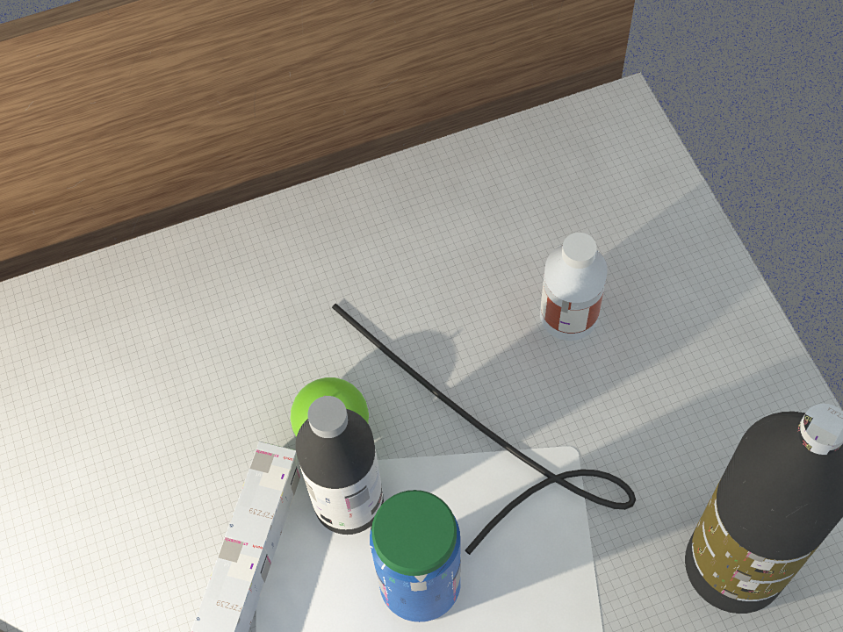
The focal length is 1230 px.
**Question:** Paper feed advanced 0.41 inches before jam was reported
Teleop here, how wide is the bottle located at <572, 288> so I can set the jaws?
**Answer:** 2.1 inches.

